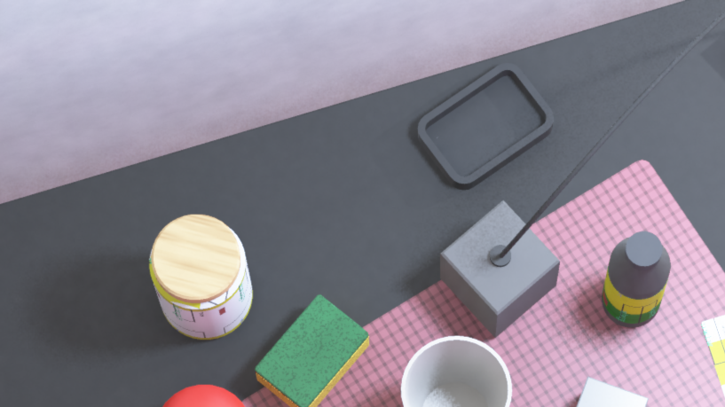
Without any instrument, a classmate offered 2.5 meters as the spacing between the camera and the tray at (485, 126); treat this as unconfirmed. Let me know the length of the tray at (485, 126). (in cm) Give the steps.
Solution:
Depth ≈ 260.2 cm
Edge pixels: (434, 161), (536, 91)
Apparent span = √((536 − 434)² + (161 − 91)²) = 124 px
Focal length ≈ 2970 px
Physical span = depth × apparent span ÷ focal length = 260.2 × 124 ÷ 2970 = 10.9 cm
